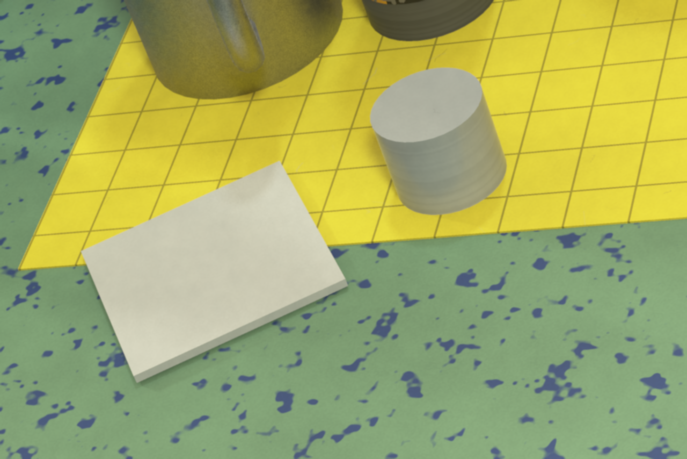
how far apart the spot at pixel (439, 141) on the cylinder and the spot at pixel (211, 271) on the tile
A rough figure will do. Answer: 8 cm.
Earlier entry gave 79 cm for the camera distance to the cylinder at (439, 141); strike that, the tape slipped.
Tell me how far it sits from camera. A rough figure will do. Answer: 78 cm.
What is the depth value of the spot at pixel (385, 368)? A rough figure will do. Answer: 75 cm.
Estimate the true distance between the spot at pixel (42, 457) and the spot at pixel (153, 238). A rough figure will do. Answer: 9 cm.
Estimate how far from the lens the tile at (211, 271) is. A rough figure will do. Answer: 80 cm.
